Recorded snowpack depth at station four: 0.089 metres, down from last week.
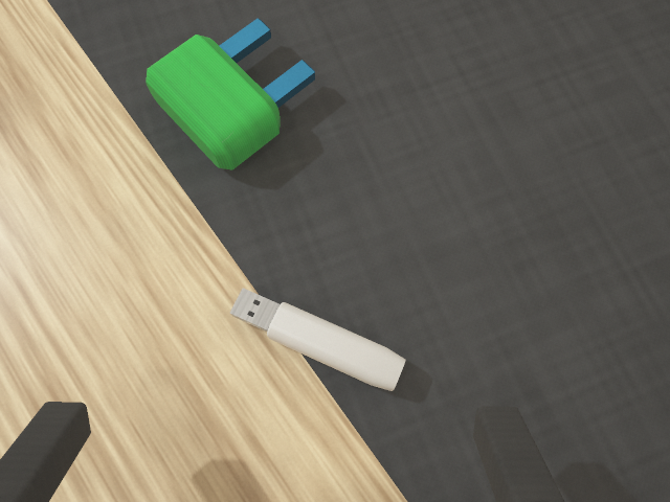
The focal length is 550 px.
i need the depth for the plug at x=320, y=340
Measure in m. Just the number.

0.151

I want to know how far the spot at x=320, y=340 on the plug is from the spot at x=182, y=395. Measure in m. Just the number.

0.043

